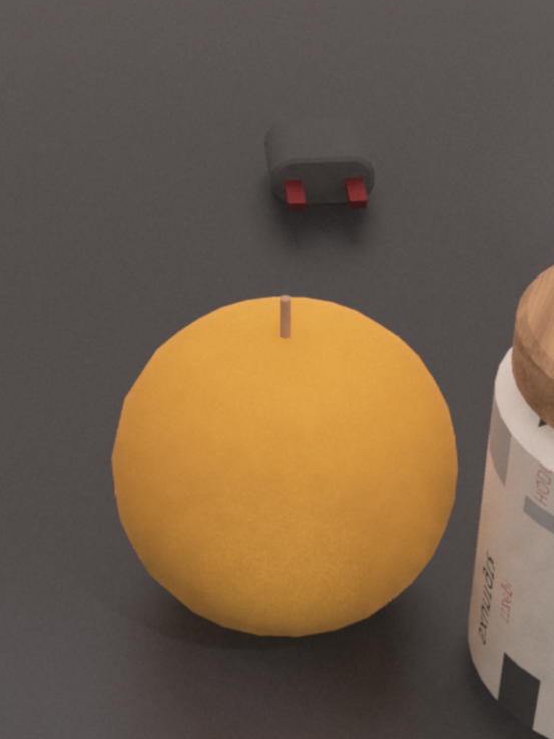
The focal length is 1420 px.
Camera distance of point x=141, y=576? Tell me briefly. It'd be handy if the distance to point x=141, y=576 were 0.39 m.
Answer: The z-distance from the camera to point x=141, y=576 is 0.368 m.
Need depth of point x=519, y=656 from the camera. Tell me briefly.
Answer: The camera sees point x=519, y=656 at a depth of 0.312 m.
